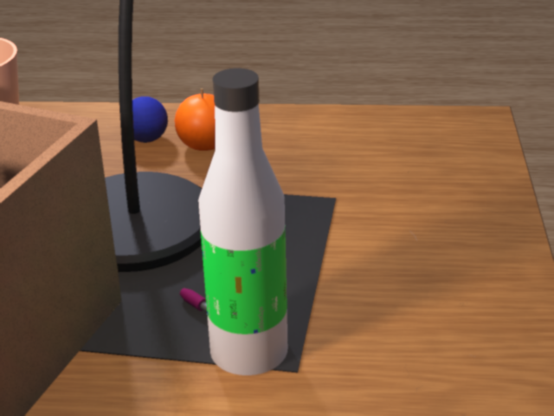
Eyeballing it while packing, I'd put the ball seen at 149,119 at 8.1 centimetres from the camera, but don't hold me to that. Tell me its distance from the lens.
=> About 102.2 centimetres
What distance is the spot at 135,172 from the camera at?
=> About 88.3 centimetres
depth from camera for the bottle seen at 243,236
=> About 67.8 centimetres
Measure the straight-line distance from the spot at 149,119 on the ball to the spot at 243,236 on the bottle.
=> About 37.7 centimetres
